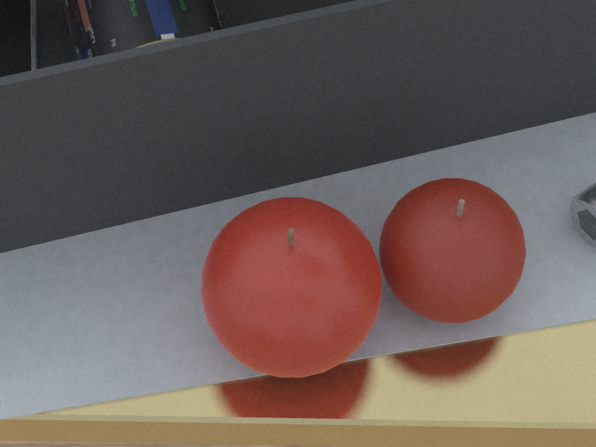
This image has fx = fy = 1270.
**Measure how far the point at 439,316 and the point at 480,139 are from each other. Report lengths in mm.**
122mm.

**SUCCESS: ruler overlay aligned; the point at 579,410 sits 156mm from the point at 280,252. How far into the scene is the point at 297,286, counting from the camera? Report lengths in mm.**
517mm.

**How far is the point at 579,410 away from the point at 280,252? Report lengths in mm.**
156mm.

